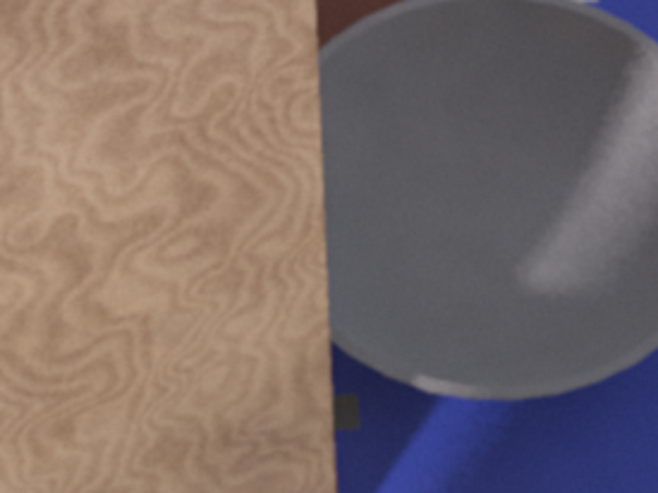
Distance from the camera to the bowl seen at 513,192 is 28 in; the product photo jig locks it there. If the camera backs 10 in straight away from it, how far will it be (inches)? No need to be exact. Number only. 38
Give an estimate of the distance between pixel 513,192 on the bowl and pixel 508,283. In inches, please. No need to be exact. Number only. 1
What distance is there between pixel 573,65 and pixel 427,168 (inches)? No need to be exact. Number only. 2
